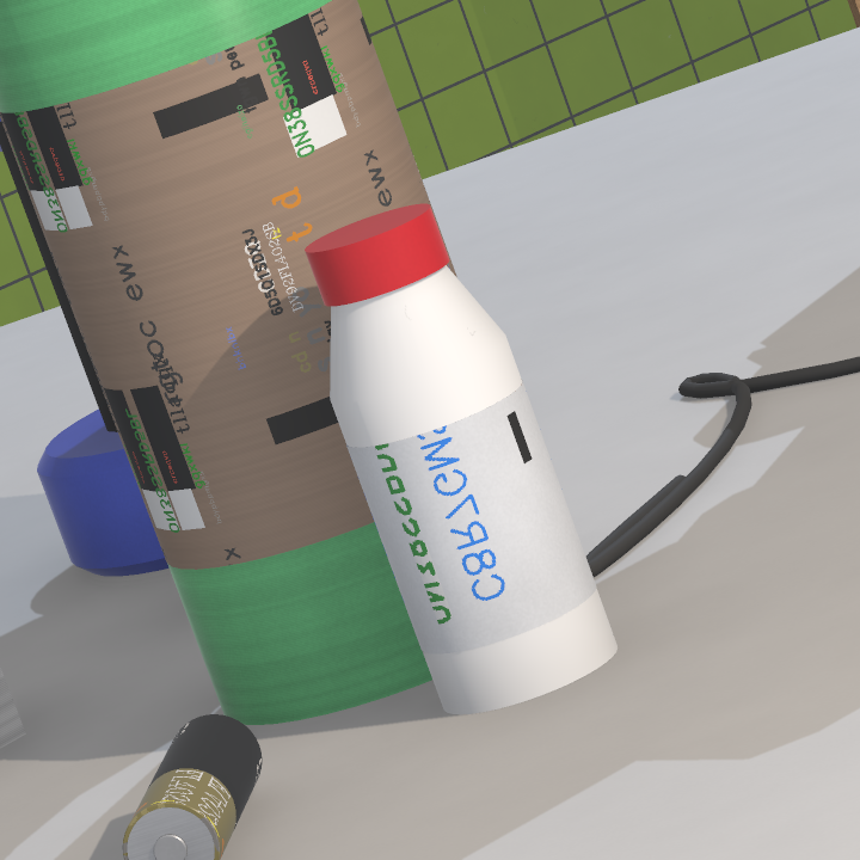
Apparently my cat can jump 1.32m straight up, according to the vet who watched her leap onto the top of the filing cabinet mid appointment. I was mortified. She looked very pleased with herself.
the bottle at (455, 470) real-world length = 0.11m
